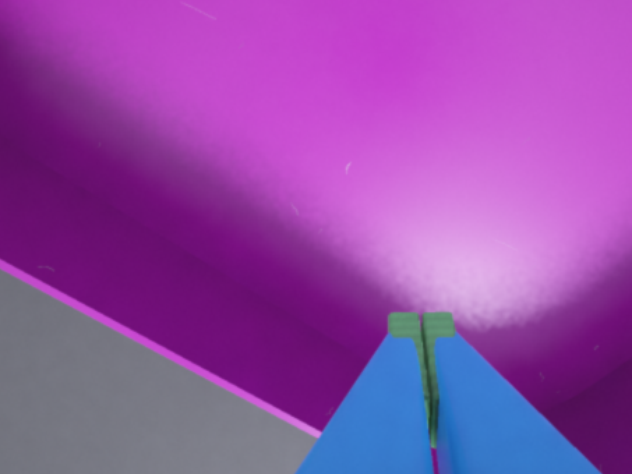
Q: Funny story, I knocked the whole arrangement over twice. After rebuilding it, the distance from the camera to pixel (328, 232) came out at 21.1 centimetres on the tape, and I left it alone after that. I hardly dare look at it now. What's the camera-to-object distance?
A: 21.1 centimetres
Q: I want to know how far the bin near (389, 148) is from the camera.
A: 19.1 centimetres
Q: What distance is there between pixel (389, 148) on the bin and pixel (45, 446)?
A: 23.9 centimetres
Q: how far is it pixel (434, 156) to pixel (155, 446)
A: 20.6 centimetres
